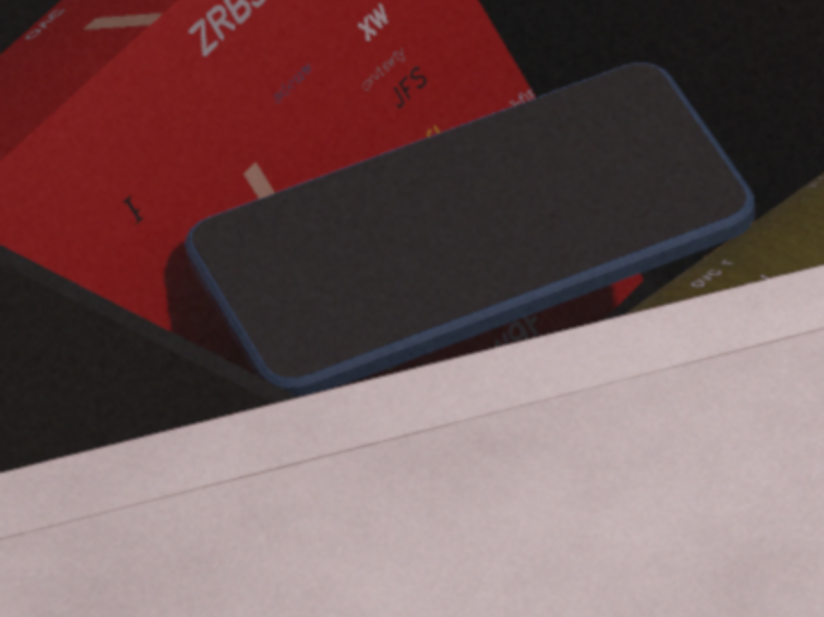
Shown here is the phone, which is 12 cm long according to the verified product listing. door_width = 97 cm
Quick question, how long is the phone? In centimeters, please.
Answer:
12
